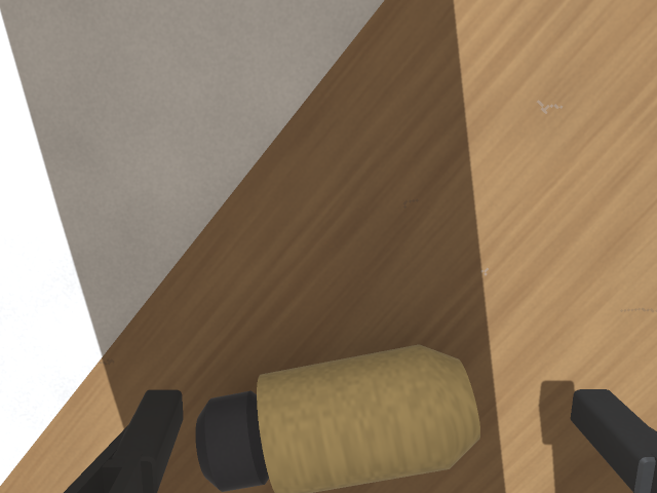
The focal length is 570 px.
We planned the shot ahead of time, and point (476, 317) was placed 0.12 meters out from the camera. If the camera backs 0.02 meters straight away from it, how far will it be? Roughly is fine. 0.14 meters
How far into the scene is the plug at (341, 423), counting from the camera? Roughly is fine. 0.1 meters
